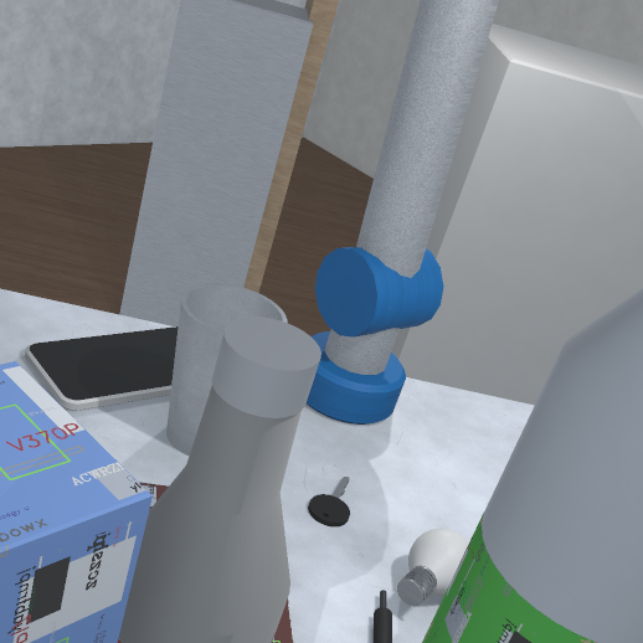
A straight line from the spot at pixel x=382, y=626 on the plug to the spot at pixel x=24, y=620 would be 30cm long.
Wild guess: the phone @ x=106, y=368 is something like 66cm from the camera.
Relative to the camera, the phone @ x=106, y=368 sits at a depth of 65cm.
